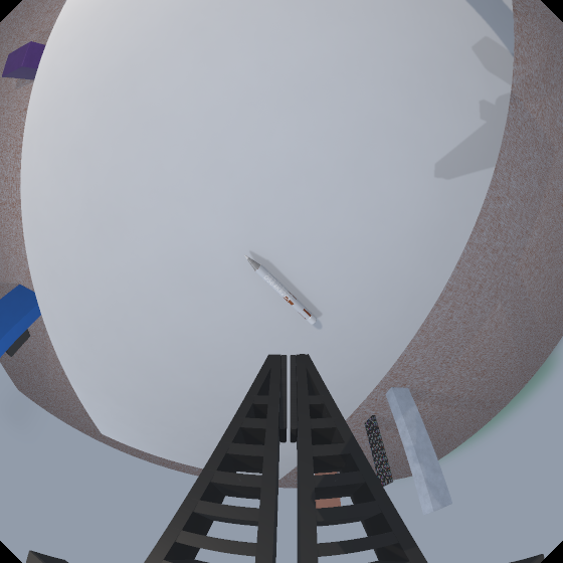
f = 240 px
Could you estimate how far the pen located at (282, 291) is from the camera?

20.6 cm

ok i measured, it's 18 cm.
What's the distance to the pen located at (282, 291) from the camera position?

18 cm

